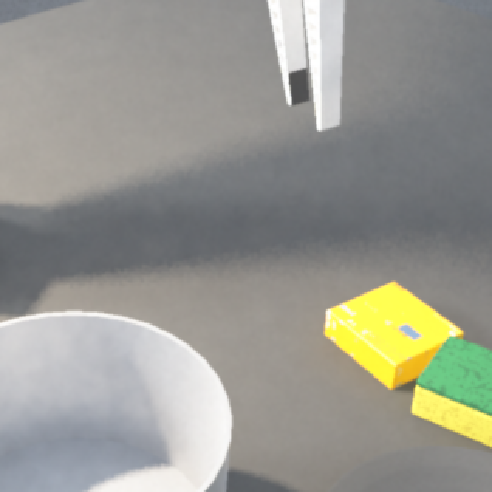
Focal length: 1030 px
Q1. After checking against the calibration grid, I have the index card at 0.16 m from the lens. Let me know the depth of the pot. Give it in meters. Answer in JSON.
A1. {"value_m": 0.739}

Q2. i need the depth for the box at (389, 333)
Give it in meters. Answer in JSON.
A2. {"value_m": 0.81}

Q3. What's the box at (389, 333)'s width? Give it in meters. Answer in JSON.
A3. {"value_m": 0.08}

